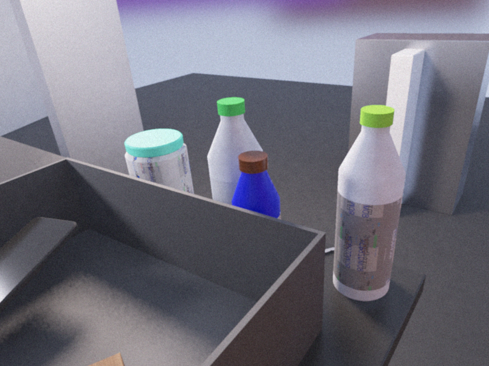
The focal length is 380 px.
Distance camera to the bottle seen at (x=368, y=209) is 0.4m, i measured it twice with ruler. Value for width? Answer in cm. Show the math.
Distance from the camera = 40.0 cm (as stated)
Edges: (337, 200), (400, 204)
Span in pixels = sqrt((400 - 337)^2 + (204 - 200)^2) = 63 px
Physical span = distance from the camera * span in pixels / focal length = 40.0 * 63 / 380 = 6.6 cm
